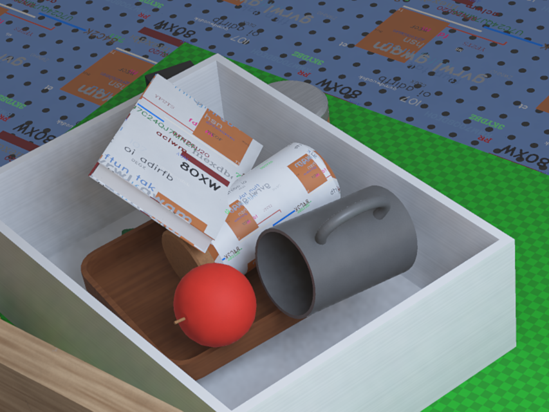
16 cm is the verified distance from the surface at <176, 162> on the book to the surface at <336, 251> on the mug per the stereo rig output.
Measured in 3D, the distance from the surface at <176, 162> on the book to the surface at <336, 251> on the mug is 16 cm.
